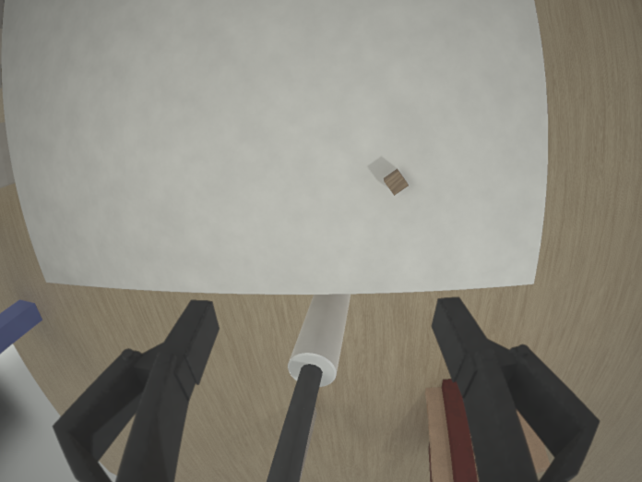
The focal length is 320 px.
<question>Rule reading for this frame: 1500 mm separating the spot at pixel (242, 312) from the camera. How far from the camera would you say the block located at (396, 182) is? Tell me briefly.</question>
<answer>That's 398 mm.</answer>
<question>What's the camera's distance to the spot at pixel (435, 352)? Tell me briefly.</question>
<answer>1400 mm.</answer>
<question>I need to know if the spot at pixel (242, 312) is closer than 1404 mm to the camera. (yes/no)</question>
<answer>no</answer>
